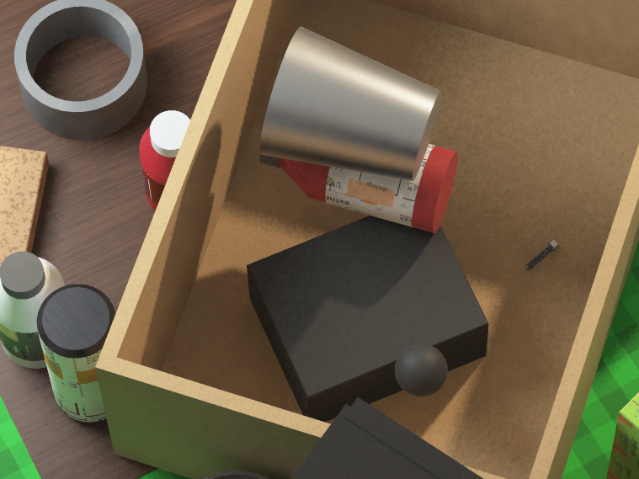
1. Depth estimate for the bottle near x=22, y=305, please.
2.26 m.
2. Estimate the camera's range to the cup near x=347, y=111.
2.2 m.
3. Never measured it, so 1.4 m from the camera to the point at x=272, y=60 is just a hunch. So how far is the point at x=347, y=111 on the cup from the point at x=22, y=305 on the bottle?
0.26 m.
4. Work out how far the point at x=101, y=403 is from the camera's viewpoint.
2.29 m.
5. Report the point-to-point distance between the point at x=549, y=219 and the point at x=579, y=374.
0.25 m.
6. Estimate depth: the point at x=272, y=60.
2.41 m.
